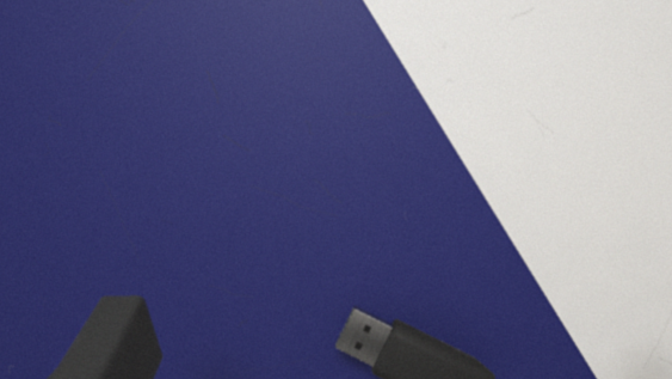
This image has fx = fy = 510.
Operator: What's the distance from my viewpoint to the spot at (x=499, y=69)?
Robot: 14.4 cm, roughly.
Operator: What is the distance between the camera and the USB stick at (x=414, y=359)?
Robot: 13.7 cm or so.
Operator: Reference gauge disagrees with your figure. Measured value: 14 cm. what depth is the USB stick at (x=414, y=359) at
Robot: 14 cm, going by the figure you gave.
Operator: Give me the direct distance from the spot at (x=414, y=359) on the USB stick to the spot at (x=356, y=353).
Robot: 1.6 cm
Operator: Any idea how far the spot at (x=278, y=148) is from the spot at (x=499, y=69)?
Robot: I get 6.8 cm.
